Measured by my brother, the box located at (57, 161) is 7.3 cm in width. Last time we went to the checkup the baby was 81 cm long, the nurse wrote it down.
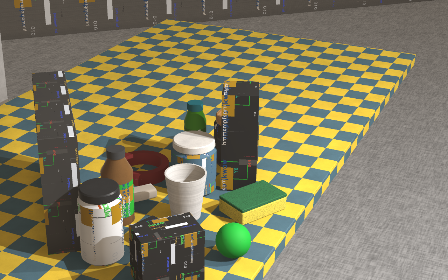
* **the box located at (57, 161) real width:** 7.3 cm
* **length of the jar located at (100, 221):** 17 cm
